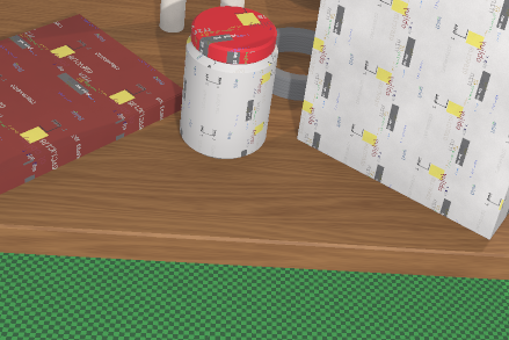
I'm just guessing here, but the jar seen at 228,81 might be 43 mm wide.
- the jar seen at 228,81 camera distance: 721 mm
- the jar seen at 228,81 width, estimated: 72 mm
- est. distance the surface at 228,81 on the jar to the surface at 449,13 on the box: 185 mm
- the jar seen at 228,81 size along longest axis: 128 mm
